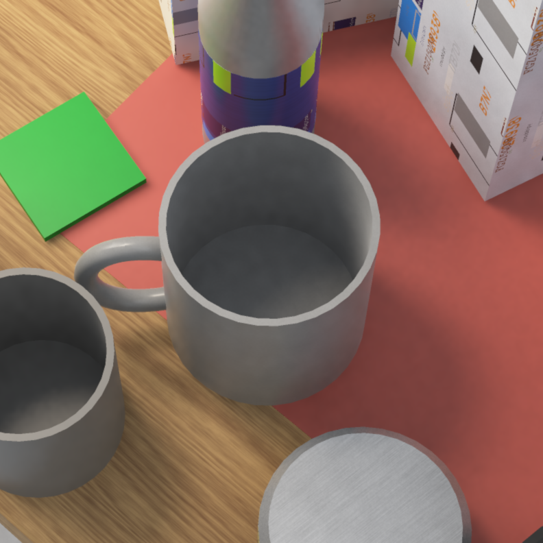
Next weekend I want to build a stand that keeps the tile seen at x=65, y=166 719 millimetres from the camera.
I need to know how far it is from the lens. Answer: The camera is separated from the tile seen at x=65, y=166 by 833 millimetres.
